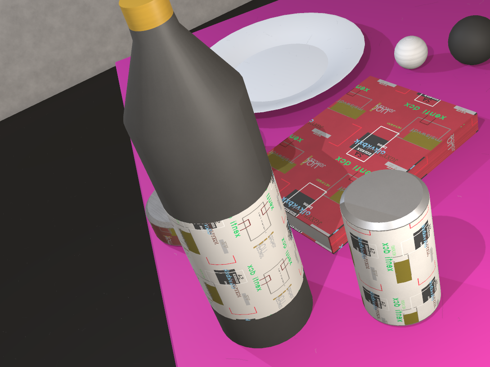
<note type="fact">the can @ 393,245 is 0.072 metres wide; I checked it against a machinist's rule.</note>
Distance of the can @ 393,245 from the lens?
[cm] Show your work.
Actual size = 7.2 cm (given)
Edge pixels: (351, 256), (434, 239)
Size in the image = √((434 - 351)² + (256 - 239)²) = 85 px
Focal length ≈ 660 px
Distance from the camera = focal length · actual size / size in the image = 660 · 7.2 / 85 = 55.9 cm
